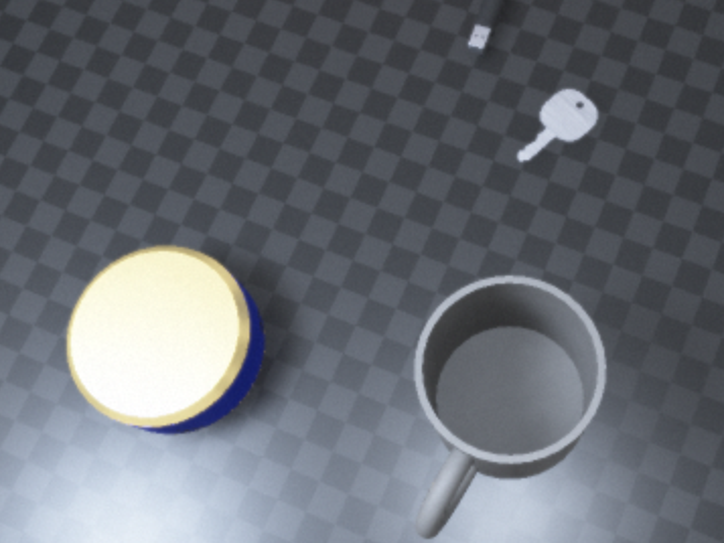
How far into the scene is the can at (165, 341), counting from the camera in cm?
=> 42
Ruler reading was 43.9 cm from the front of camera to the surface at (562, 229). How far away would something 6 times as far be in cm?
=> 263.4
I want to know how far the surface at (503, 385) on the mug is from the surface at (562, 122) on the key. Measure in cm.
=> 13.8
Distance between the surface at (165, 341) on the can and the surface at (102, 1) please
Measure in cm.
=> 21.2
